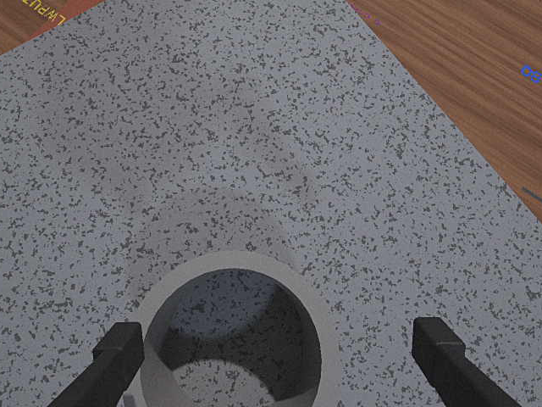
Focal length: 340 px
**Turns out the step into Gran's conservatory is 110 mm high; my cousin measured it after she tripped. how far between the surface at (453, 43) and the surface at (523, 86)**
56 mm

